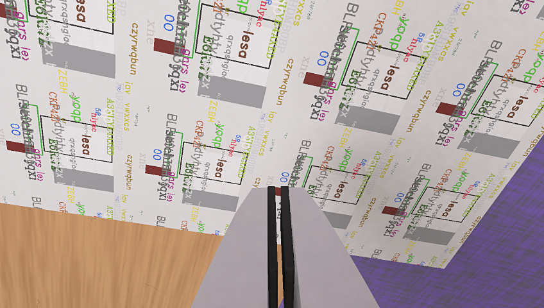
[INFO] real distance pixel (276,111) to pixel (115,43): 0.077 meters.
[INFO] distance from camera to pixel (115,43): 0.16 meters.
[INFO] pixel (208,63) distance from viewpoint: 0.166 meters.
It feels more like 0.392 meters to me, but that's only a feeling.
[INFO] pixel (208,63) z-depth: 0.166 meters.
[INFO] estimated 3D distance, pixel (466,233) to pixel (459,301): 0.072 meters.
